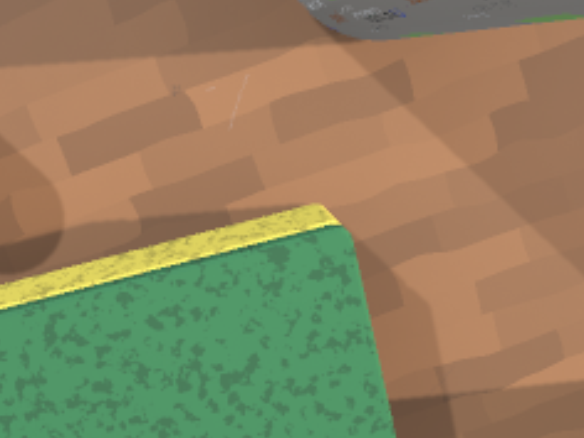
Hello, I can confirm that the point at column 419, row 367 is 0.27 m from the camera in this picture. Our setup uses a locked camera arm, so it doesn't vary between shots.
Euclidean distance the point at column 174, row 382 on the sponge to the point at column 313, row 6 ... 0.12 m
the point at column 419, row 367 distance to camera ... 0.27 m
